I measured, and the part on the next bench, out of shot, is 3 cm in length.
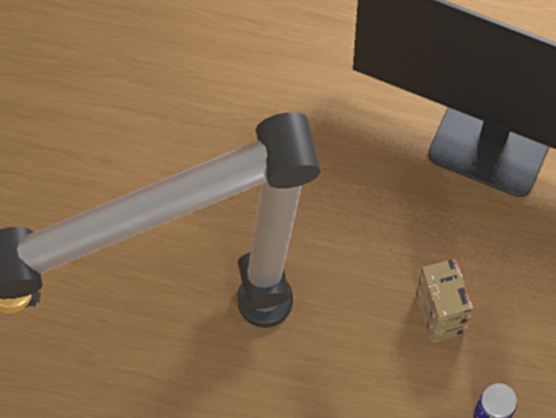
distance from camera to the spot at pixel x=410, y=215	297 cm
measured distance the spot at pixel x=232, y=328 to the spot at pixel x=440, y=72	63 cm
